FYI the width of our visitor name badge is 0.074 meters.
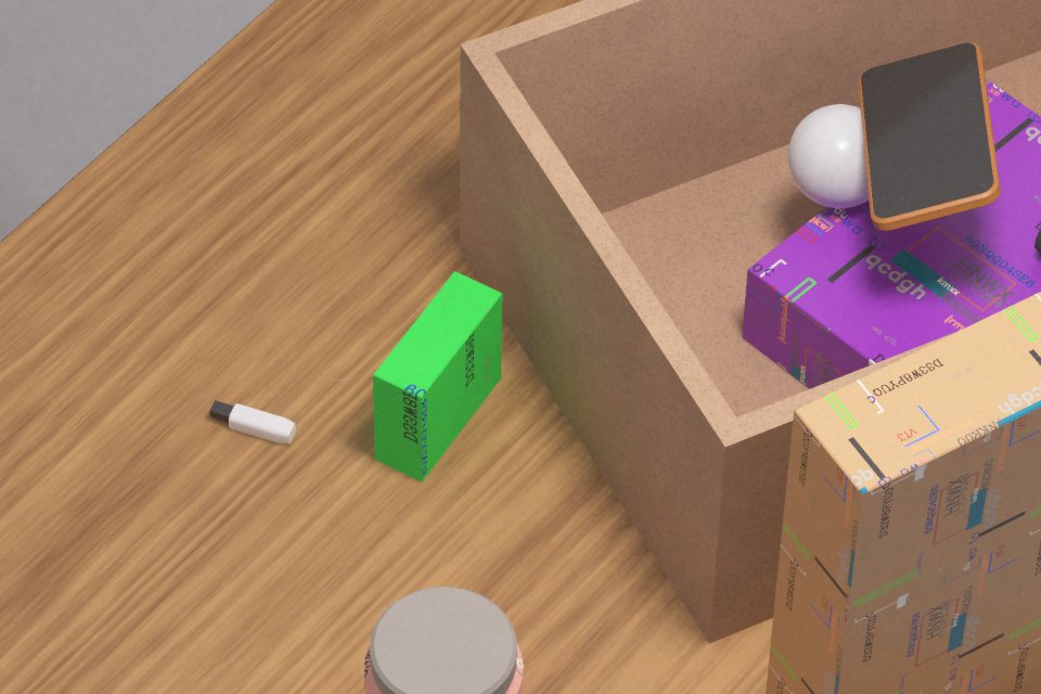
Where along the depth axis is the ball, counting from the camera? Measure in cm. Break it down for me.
Real size ~ 4.3 cm
Edges: (788, 161), (864, 153)
Size in pixels = sqrt((864 - 788)**2 + (161 - 153)**2) = 76 px
Focal length ~ 4320 px
Depth = focal length * real size / size in pixels = 4320 * 4.3 / 76 = 244.4 cm
